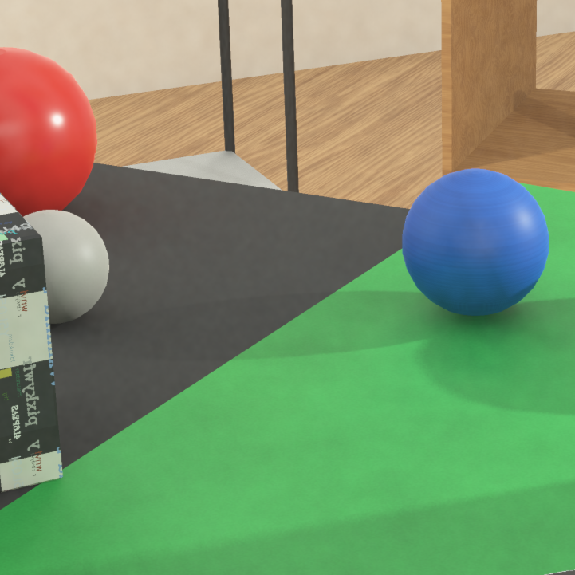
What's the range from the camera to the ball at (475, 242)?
62.7 centimeters
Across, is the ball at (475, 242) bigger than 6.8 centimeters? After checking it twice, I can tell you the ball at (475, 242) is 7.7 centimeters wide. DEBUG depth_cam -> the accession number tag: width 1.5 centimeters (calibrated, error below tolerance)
Yes
